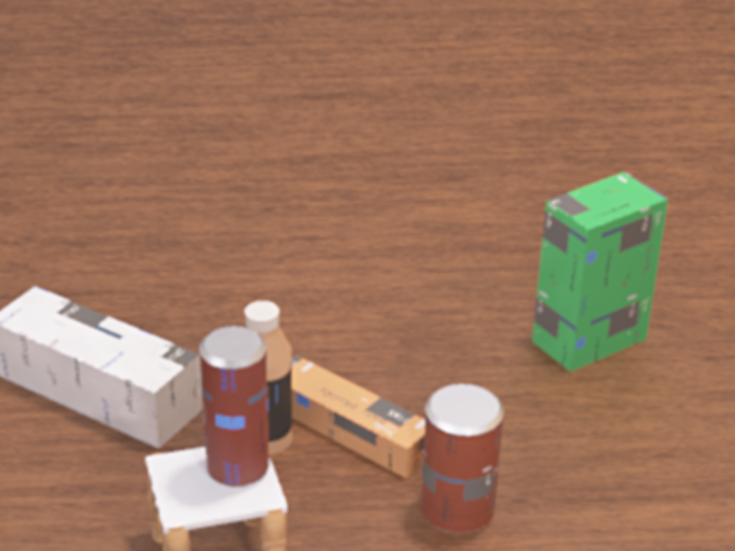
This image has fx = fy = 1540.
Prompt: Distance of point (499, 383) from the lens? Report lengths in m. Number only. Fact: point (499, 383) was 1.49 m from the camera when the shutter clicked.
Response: 1.49

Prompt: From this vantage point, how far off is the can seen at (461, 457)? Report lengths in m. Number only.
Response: 1.26

